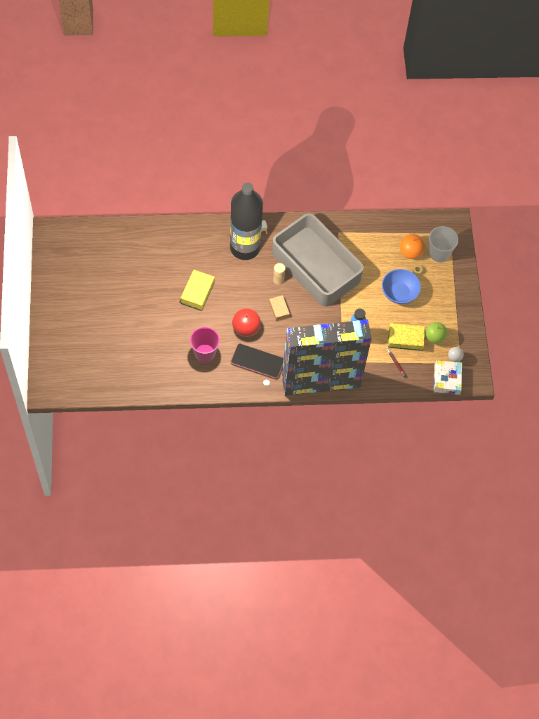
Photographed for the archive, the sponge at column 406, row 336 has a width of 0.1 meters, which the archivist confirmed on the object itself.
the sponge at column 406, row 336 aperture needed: 0.1 meters
